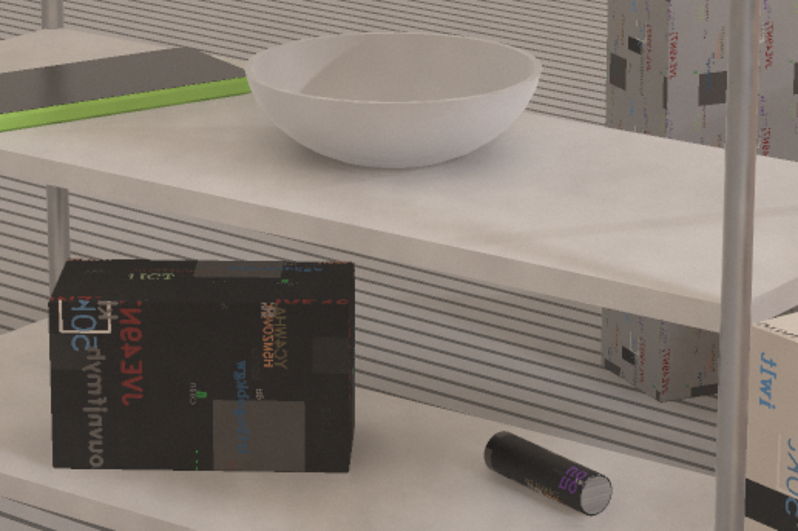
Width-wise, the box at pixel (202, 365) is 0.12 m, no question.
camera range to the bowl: 1.3 m
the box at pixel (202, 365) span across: 0.12 m
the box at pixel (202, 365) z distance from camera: 1.29 m
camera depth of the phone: 1.32 m
